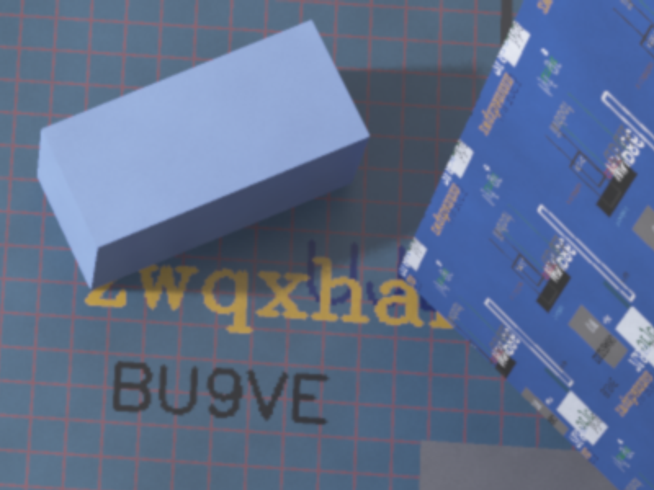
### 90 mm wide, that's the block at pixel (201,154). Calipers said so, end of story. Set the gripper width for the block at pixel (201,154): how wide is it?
90 mm

